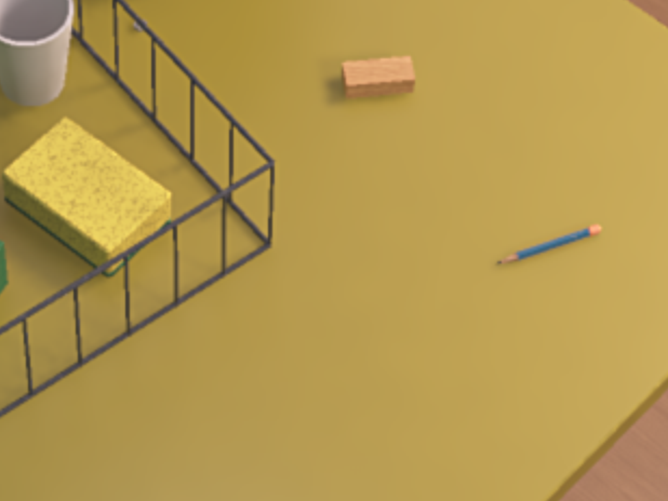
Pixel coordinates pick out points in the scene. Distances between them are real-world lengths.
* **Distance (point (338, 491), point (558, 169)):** 0.35 meters
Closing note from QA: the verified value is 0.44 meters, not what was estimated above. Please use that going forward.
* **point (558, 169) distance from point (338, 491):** 0.44 meters
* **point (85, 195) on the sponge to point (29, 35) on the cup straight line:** 0.22 meters
